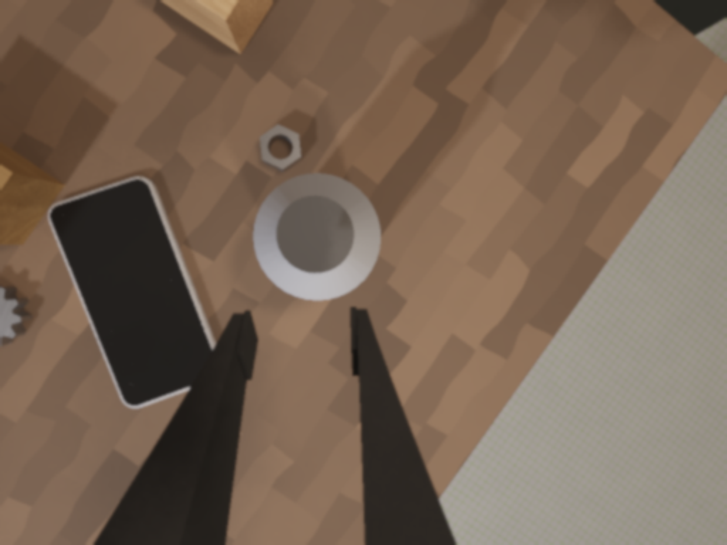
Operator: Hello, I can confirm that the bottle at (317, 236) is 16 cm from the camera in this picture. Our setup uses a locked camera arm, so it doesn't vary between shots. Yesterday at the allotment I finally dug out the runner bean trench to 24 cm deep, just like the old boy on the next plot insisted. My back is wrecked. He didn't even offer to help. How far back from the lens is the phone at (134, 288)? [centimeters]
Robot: 27.9 cm
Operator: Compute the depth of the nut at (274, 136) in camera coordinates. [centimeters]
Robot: 27.9 cm
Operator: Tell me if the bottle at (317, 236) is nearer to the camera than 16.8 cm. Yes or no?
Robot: yes
